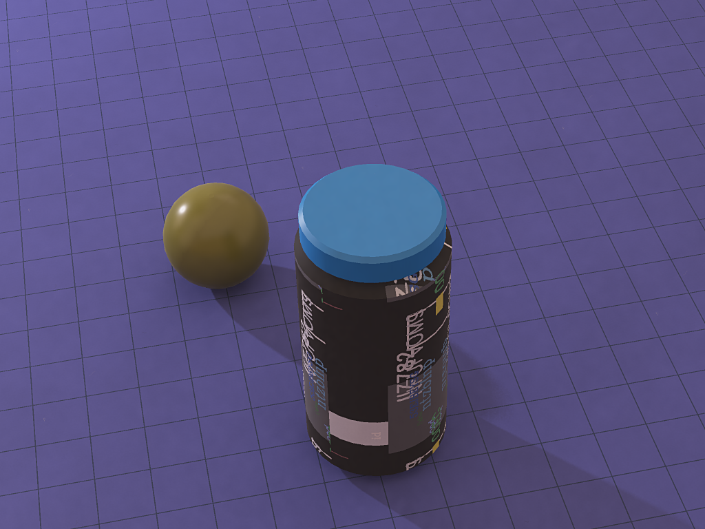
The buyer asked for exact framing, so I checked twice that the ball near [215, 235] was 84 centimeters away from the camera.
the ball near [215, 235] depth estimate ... 84 centimeters
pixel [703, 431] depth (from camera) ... 80 centimeters
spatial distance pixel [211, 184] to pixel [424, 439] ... 21 centimeters
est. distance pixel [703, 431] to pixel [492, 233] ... 19 centimeters
